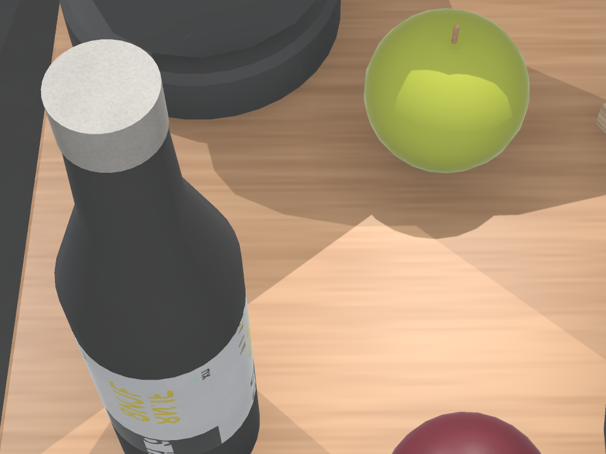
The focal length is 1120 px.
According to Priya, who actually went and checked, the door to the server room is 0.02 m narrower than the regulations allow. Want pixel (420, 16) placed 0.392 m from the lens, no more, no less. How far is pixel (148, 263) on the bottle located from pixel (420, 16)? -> That's roughly 0.236 m.
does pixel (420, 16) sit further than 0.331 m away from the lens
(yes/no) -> yes
